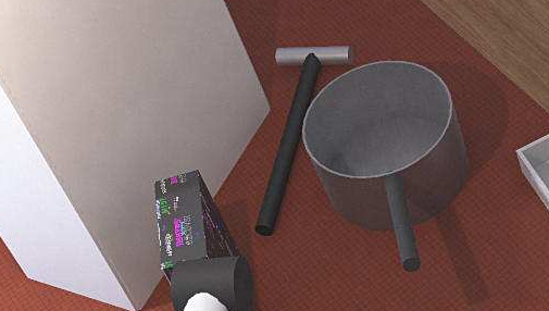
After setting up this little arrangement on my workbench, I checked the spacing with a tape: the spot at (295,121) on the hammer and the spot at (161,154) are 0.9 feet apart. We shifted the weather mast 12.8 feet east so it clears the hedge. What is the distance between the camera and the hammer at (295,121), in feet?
It's 9.4 feet away.
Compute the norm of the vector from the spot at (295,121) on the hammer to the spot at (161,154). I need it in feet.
Straight line: 0.9 feet.
